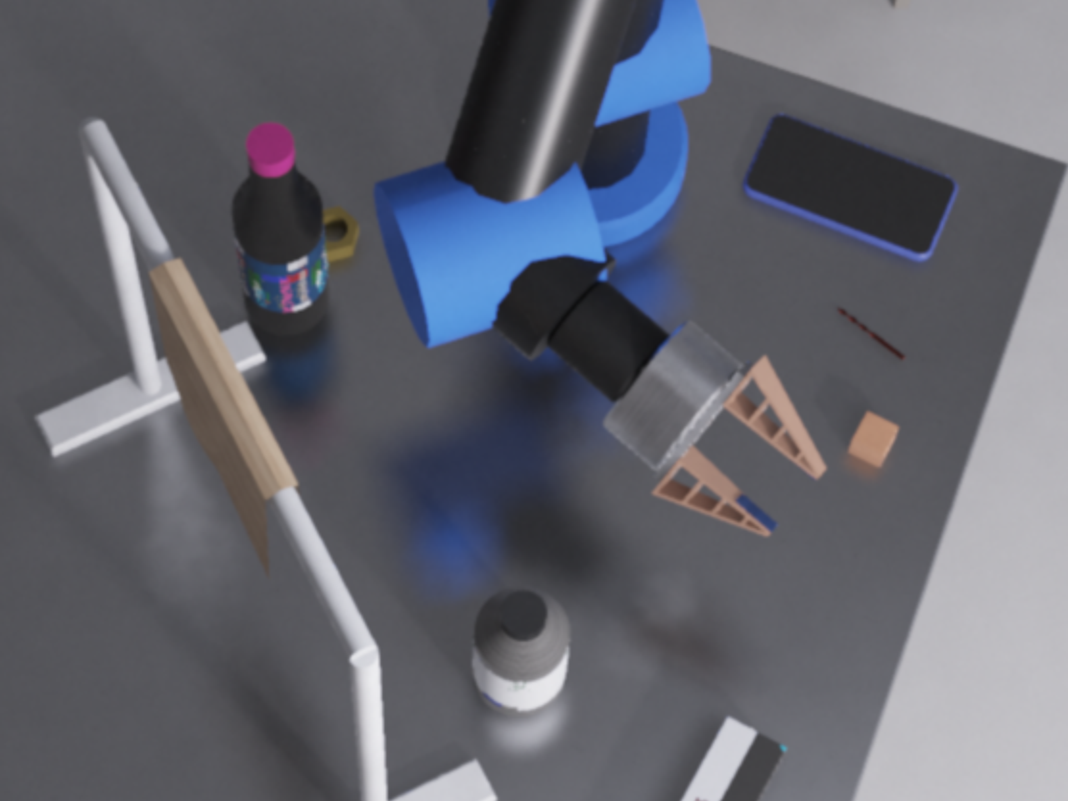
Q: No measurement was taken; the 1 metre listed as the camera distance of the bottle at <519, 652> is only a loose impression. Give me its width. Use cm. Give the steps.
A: Depth ≈ 194.6 cm
Opposite edges: (473, 647), (565, 655)
Span in pixels = √((565 − 473)² + (655 − 647)²) = 92 px
Focal length ≈ 3050 px
Physical span = depth × span in pixels / focal length = 194.6 × 92 / 3050 = 5.9 cm
